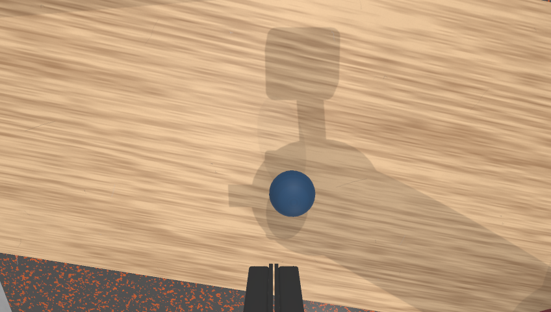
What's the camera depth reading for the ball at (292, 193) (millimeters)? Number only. 166
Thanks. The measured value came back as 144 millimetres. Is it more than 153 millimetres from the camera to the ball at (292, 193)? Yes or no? no
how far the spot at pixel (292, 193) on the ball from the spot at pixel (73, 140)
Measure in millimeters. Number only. 137
